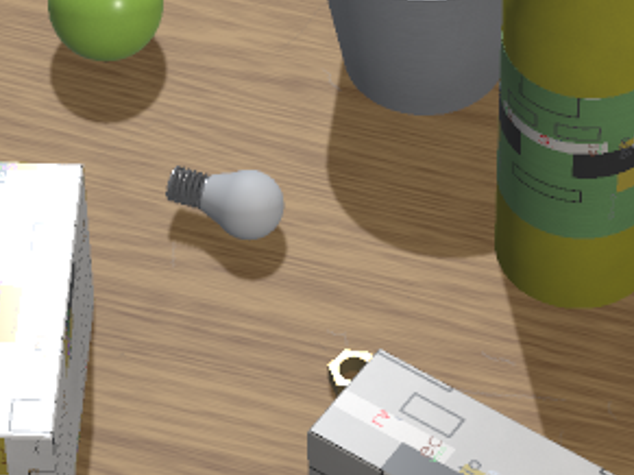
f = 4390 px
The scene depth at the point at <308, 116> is 1.64 meters.
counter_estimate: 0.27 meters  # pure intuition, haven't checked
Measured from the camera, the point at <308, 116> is 1.64 meters away.
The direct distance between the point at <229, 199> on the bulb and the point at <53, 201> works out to 0.09 meters.
